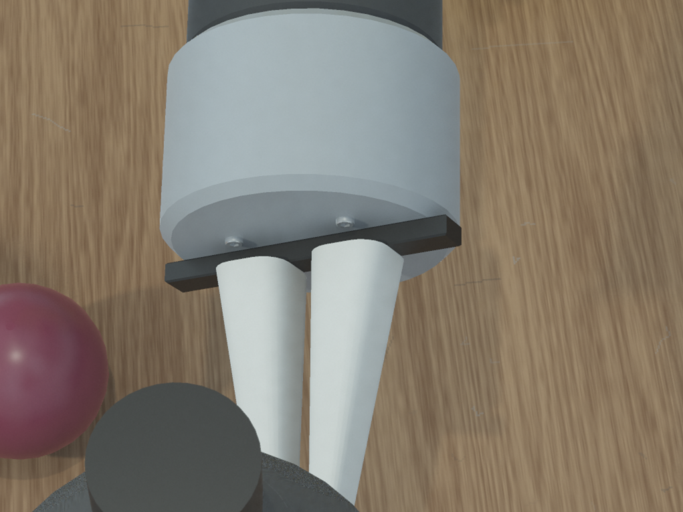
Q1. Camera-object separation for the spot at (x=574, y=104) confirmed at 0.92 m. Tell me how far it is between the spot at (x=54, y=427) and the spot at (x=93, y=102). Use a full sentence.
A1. The Euclidean distance from the spot at (x=54, y=427) to the spot at (x=93, y=102) measures 0.181 m.

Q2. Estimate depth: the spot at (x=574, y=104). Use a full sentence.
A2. The distance from the camera to the spot at (x=574, y=104) is 0.92 m.

